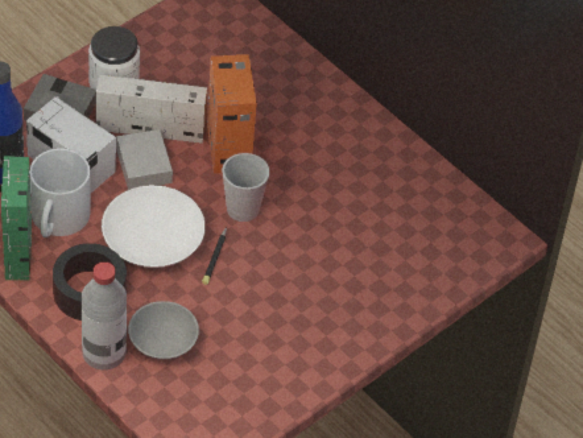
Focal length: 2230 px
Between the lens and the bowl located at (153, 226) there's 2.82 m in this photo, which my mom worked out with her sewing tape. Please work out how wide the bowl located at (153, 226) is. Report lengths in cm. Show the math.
Depth = 282.0 cm, as given
Opposite edges: (102, 226), (203, 226)
Size in the image = 203 - 102 = 101 px
Actual size = depth × size in the image / focal length = 282.0 × 101 / 2230 = 12.8 cm
